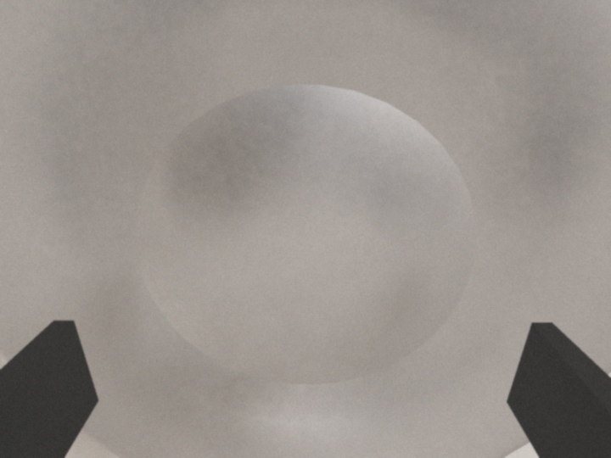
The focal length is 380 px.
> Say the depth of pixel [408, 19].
8.6 cm from the camera.
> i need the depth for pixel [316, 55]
That's 9.5 cm.
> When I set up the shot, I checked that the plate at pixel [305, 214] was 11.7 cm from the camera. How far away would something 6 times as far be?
That would be 70.2 cm.
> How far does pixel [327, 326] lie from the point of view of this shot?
The camera is 13.6 cm from pixel [327, 326].
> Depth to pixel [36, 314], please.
11.7 cm from the camera.
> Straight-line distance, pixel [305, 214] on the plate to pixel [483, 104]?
It comes to 5.7 cm.
